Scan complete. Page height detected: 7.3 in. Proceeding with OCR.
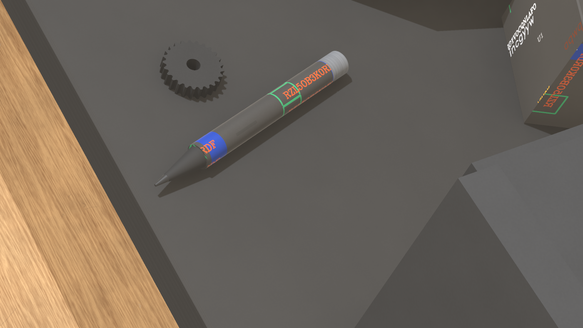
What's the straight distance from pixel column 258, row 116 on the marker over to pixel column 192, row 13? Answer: Approximately 3 in
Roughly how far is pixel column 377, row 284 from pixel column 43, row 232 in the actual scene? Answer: Approximately 31.9 in
